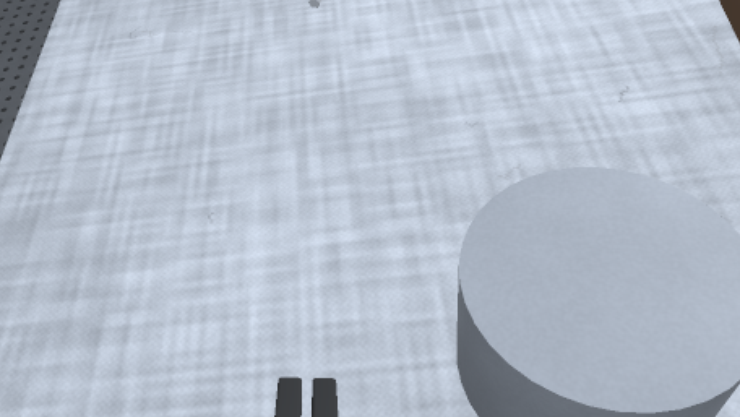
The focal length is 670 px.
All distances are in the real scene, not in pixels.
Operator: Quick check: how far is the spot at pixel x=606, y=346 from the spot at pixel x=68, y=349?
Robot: 110 mm
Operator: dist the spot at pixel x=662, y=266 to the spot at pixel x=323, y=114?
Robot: 101 mm
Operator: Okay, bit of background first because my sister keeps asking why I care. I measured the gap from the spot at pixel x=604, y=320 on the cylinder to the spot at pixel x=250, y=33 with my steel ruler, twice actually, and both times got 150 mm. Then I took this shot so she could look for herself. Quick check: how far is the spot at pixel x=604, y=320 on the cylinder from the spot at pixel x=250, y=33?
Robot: 150 mm
